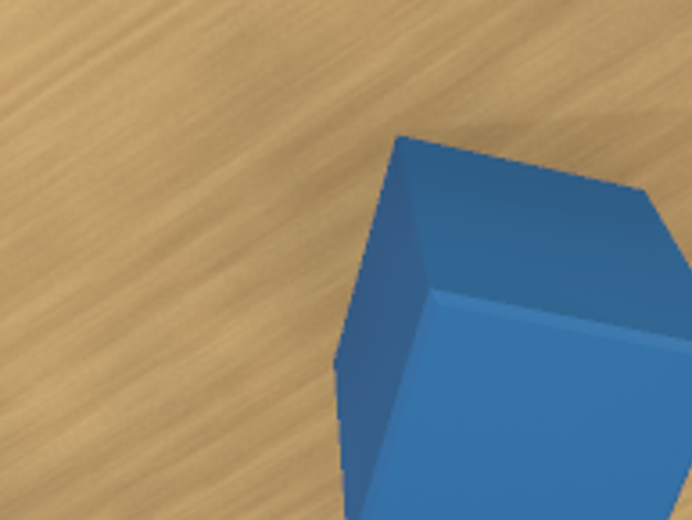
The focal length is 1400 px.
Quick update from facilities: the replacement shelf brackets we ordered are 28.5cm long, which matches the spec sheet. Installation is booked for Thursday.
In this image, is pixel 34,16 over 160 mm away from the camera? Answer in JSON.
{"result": true}
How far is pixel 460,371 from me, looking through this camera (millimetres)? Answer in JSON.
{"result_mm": 165}
